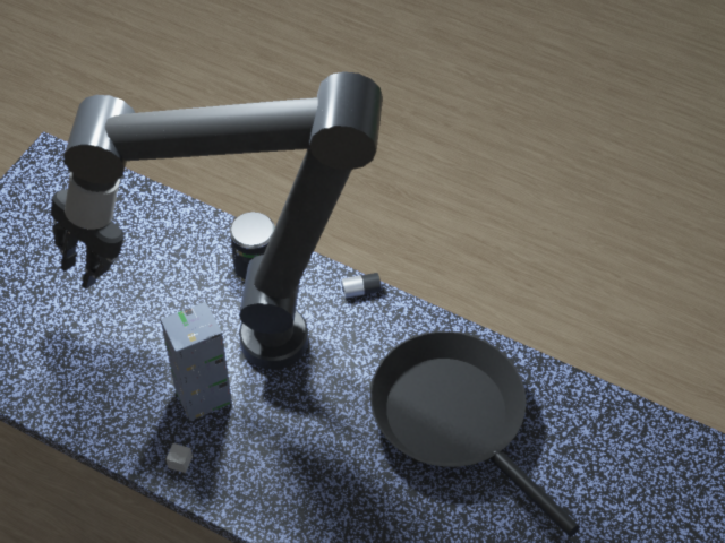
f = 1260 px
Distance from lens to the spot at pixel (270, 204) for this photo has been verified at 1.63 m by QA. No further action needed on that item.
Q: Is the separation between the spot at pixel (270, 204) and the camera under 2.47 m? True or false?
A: True.
